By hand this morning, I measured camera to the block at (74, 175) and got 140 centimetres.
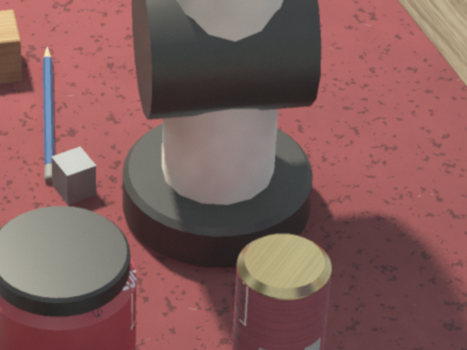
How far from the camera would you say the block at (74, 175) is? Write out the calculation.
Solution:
Distance from the camera ~ 140.0 cm, as given
No estimate is needed, so the answer is 140.0 cm.
